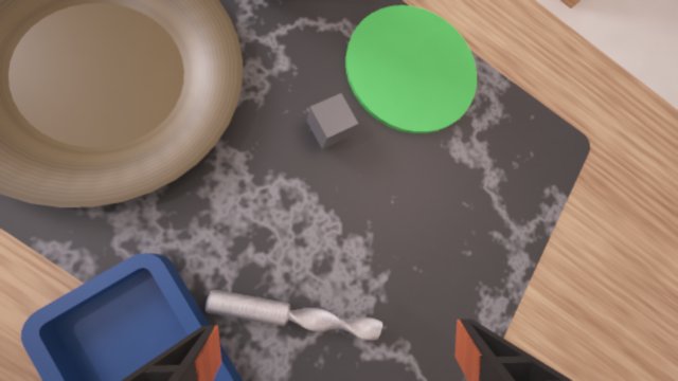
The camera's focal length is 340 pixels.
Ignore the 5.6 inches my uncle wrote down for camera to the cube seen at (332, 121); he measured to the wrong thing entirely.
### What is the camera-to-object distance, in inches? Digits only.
8.3

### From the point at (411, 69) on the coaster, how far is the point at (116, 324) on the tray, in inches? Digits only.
9.5

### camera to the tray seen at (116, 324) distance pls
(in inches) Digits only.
7.3

